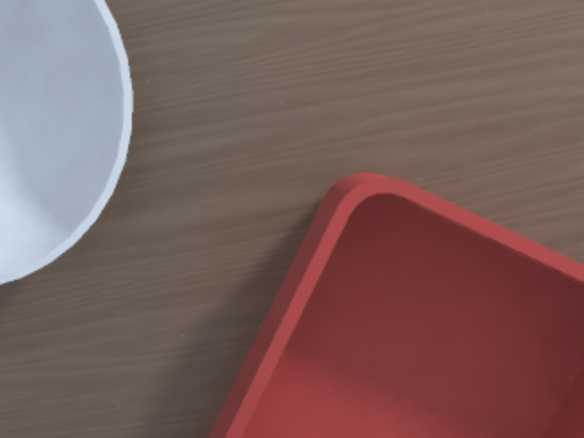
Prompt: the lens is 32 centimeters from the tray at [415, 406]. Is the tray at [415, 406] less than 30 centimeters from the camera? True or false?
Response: False

